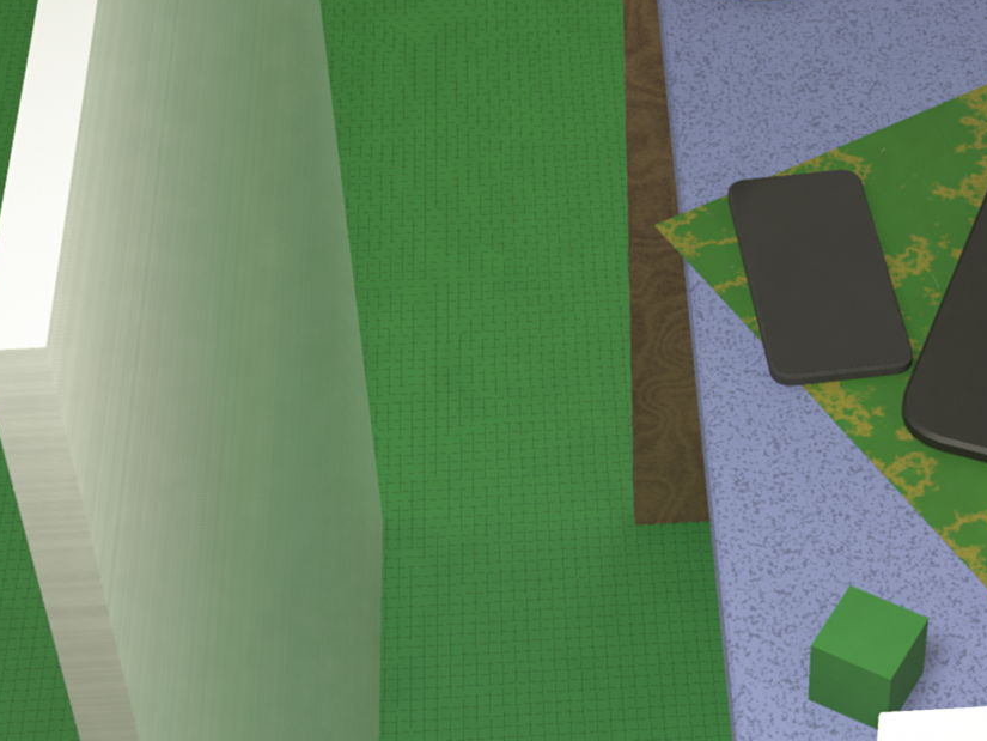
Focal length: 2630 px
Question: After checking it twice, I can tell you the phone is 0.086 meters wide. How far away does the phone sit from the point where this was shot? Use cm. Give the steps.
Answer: Actual size = 8.6 cm (as stated)
Endpoints: (750, 293), (885, 261)
Size in the image = √((885 - 750)² + (293 - 261)²) = 139 px
Depth = focal length × actual size / size in the image = 2630 × 8.6 / 139 = 162.7 cm
